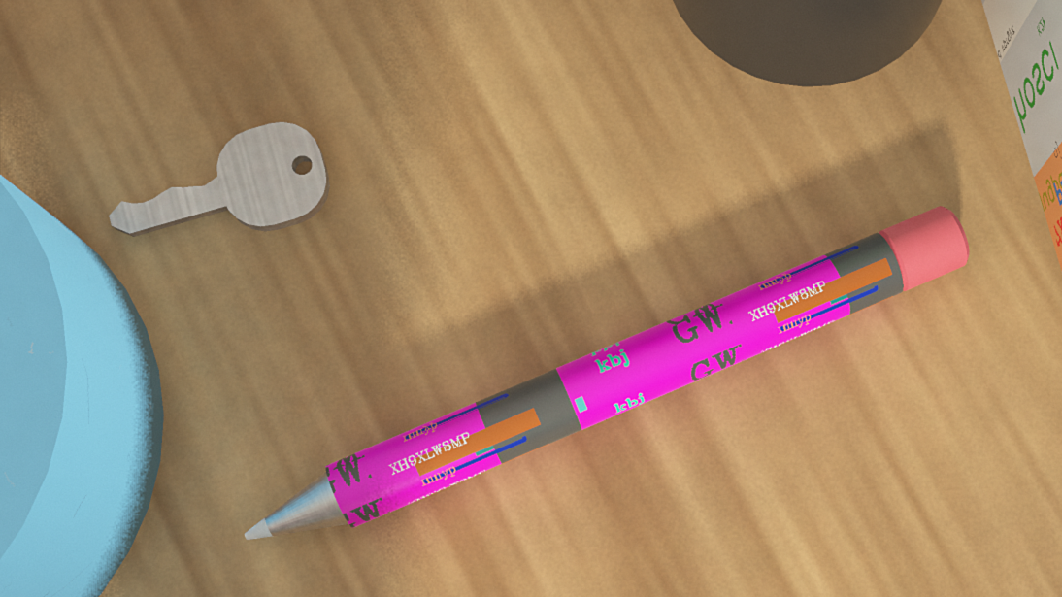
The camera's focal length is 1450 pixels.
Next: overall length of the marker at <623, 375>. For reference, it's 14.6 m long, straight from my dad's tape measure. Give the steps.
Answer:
14.6 m can't be right, so I'll go by the picture.
Depth ≈ 27.2 cm
Opposite edges: (245, 536), (964, 232)
Span in the image = √((964 - 245)² + (536 - 232)²) = 781 px
Real span = depth × span in the image / focal length = 27.2 × 781 / 1450 = 14.7 cm
